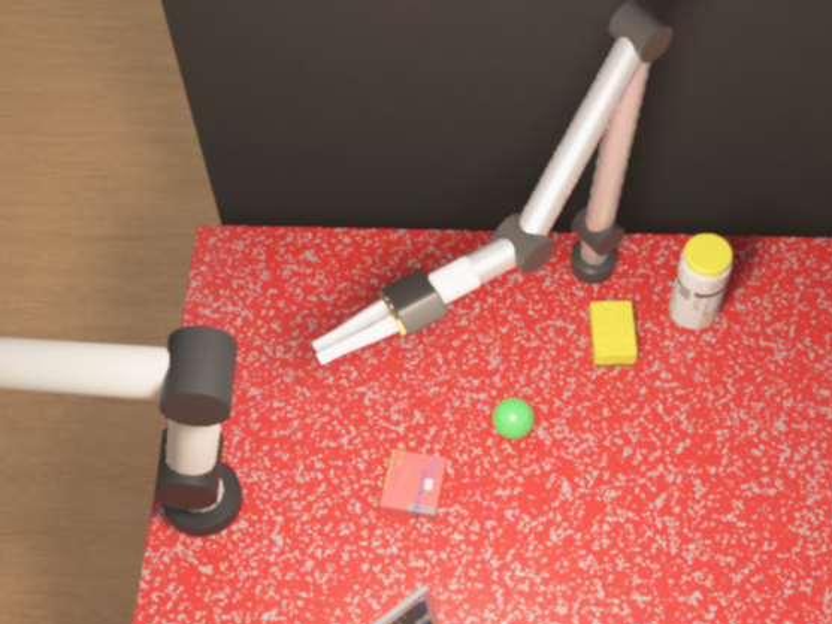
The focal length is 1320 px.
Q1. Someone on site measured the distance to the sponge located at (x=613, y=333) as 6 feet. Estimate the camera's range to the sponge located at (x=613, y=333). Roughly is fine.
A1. 6 feet

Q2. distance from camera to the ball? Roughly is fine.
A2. ~6 feet

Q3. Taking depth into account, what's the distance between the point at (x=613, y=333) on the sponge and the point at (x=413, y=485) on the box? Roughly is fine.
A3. ~1 foot

